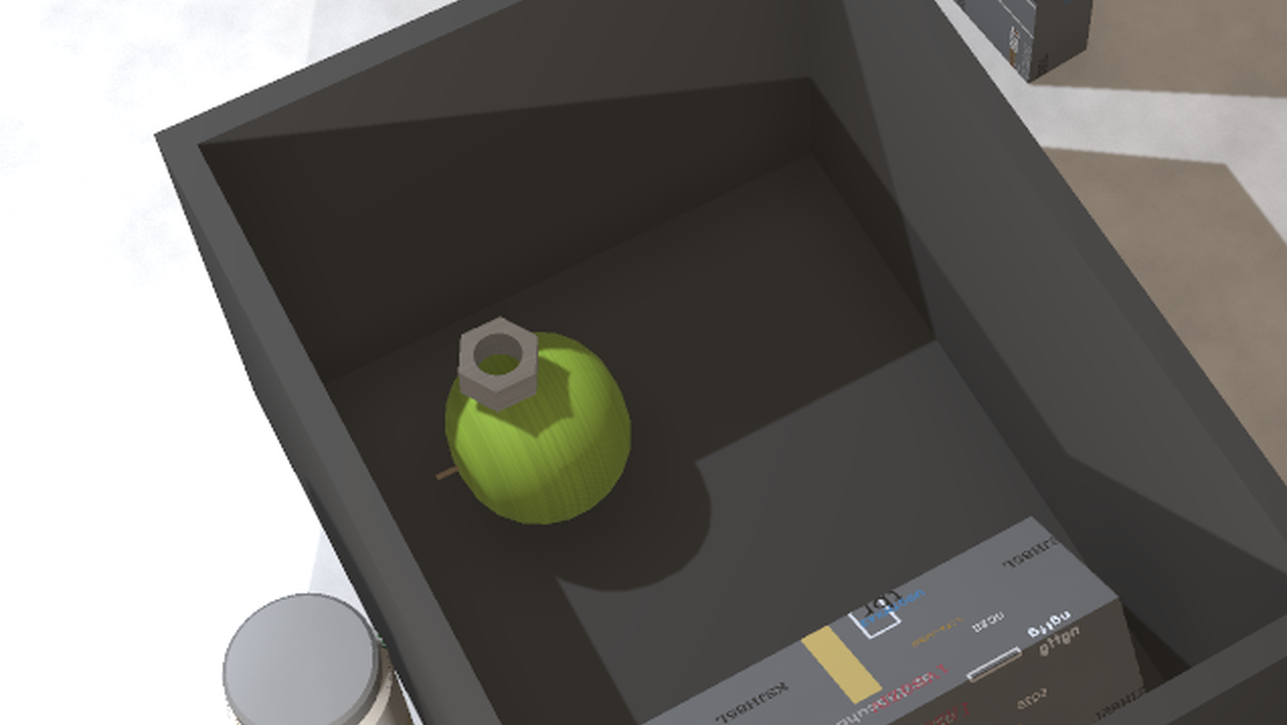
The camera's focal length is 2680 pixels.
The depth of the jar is 1.03 m.
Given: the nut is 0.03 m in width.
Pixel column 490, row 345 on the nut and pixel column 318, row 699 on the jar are 0.17 m apart.
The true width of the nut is 0.03 m.
